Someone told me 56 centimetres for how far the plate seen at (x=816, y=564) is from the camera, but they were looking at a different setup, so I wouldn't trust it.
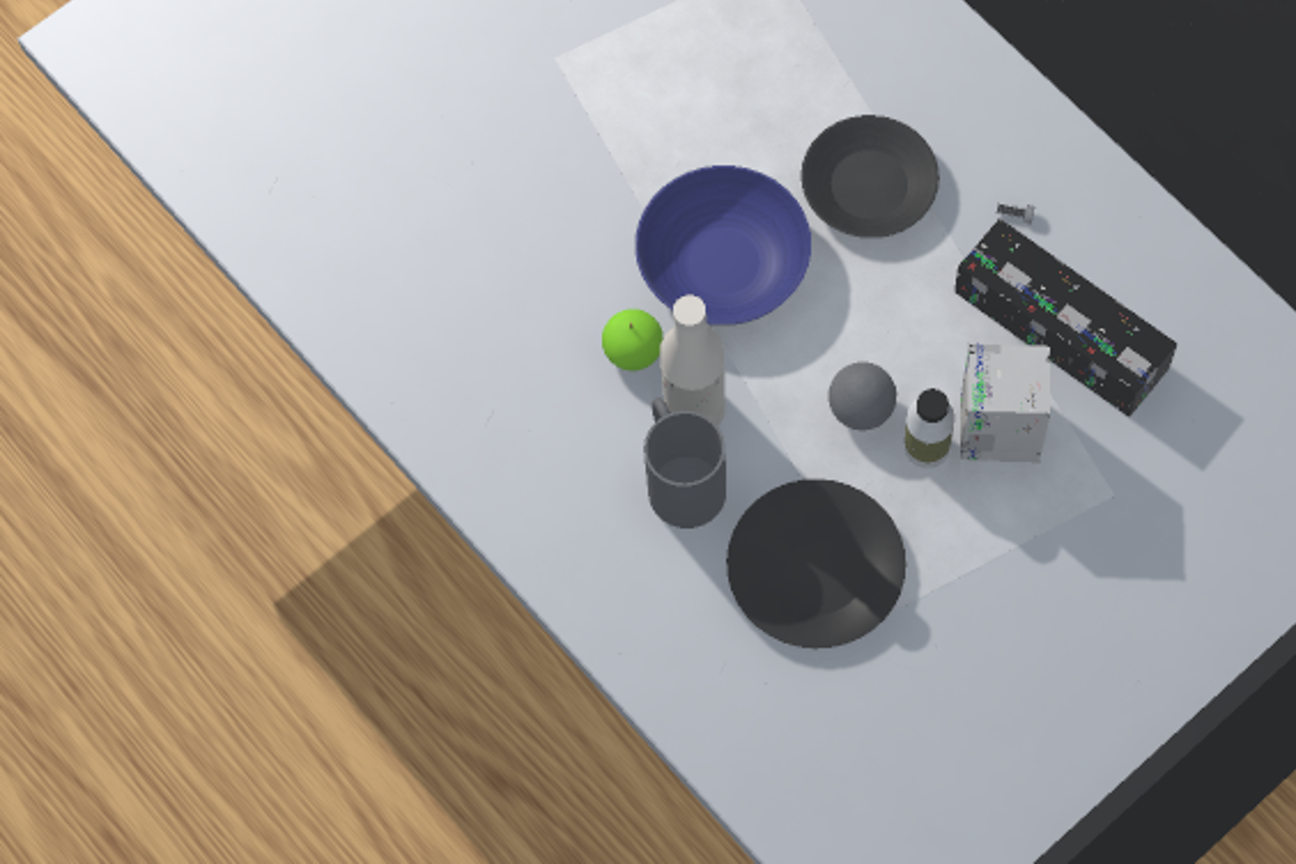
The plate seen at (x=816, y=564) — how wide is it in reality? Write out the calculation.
Distance ≈ 277.1 cm
Opposite edges: (727, 562), (904, 562)
Apparent span = 904 - 727 = 177 px
Focal length ≈ 2900 px
Real span = distance · apparent span / focal length = 277.1 · 177 / 2900 = 16.9 cm
